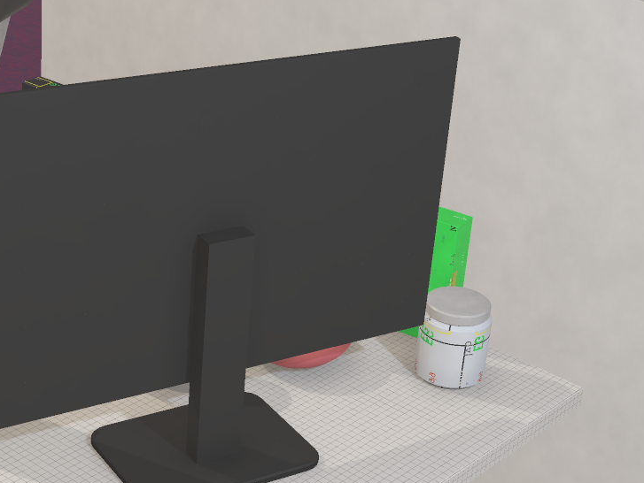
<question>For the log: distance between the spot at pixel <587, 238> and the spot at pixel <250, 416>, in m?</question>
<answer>0.66m</answer>
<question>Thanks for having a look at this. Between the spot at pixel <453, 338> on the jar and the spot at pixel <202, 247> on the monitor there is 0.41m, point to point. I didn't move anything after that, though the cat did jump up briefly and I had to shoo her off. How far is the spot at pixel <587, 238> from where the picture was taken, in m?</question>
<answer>2.18m</answer>
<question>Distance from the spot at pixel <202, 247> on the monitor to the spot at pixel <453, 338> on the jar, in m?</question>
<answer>0.41m</answer>
